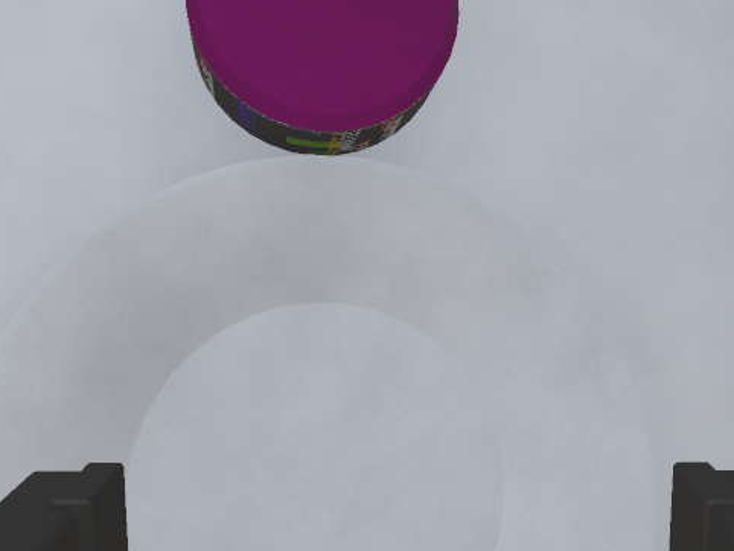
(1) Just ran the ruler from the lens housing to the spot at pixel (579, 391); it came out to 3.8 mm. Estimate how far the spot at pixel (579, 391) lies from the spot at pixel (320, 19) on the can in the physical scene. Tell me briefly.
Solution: Roughly 143 mm.
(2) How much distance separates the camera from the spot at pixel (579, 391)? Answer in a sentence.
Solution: That 3.8 mm doesn't fit this picture. I'd estimate 264 mm.
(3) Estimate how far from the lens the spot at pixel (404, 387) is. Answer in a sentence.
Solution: I'd say 268 mm.
